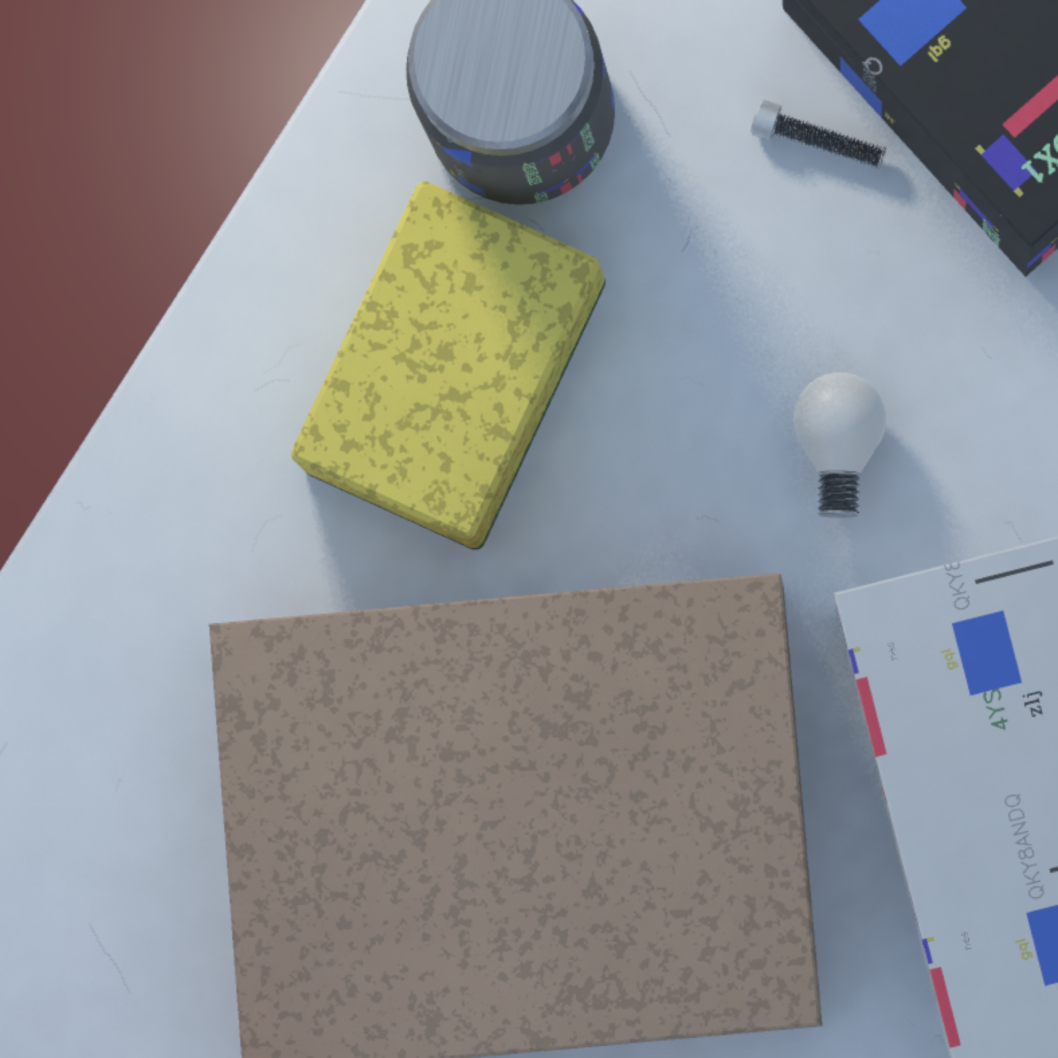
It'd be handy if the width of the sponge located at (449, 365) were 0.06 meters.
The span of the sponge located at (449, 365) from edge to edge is 0.07 meters.
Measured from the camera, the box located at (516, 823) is 1.57 meters away.
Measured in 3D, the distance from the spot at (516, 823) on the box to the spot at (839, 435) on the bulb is 0.16 meters.
